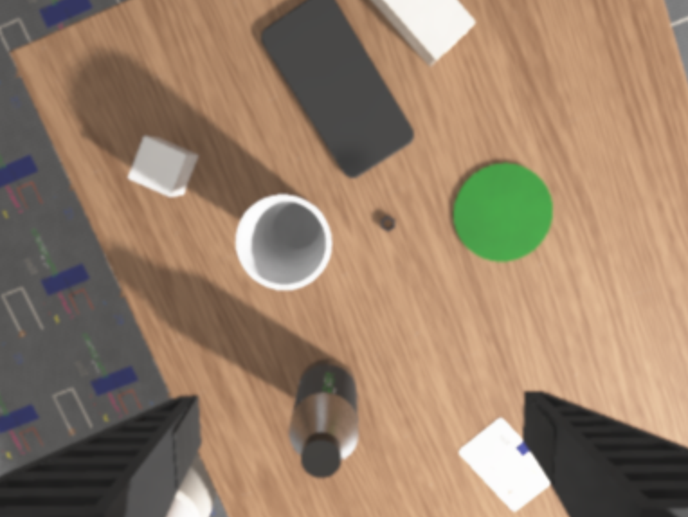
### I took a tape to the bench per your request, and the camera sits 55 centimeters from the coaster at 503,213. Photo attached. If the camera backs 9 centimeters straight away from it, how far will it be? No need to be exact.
64 centimeters

